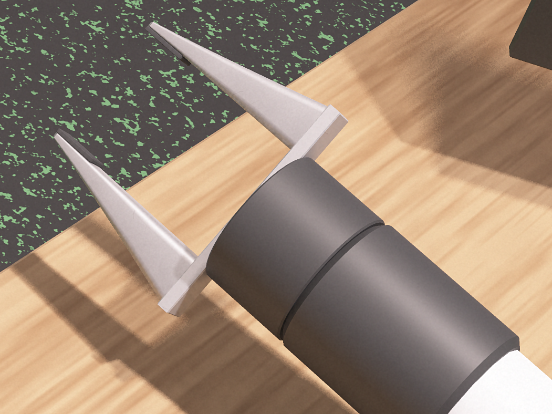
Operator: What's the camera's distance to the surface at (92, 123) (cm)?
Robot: 262.1
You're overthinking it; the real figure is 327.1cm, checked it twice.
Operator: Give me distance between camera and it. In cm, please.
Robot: 327.1
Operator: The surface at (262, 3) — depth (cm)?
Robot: 365.8
